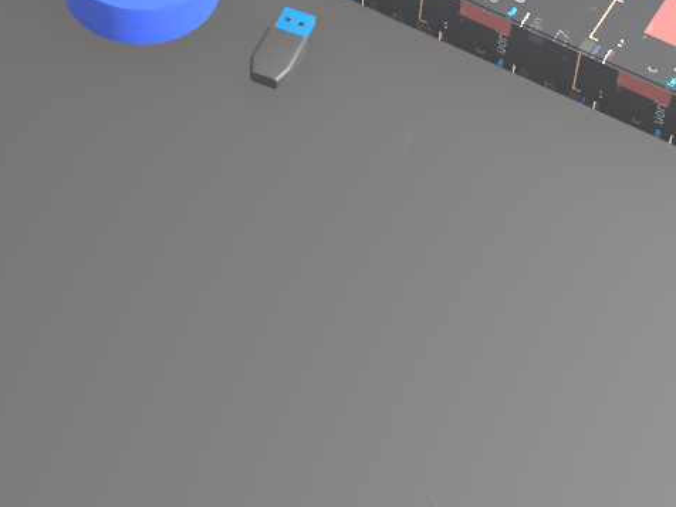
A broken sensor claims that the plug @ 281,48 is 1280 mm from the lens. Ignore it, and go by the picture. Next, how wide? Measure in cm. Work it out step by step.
Distance from the camera ~ 91.4 cm
Opposite edges: (263, 37), (301, 58)
Size in pixels = sqrt((301 - 263)**2 + (58 - 37)**2) = 43 px
Focal length ~ 2560 px
Real size = distance from the camera * size in pixels / focal length = 91.4 * 43 / 2560 = 1.5 cm
